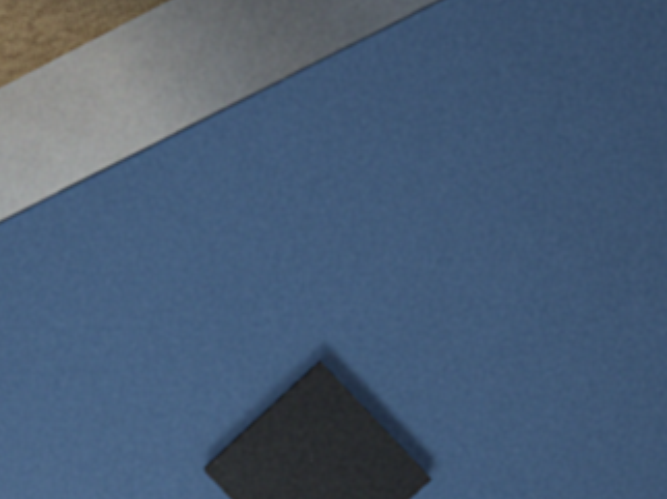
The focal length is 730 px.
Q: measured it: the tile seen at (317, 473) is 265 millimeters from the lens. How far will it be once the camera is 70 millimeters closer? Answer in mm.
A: 195 millimeters
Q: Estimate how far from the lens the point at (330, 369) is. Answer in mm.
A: about 271 millimeters
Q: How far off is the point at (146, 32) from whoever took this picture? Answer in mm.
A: about 804 millimeters
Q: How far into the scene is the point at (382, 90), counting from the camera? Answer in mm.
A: about 275 millimeters
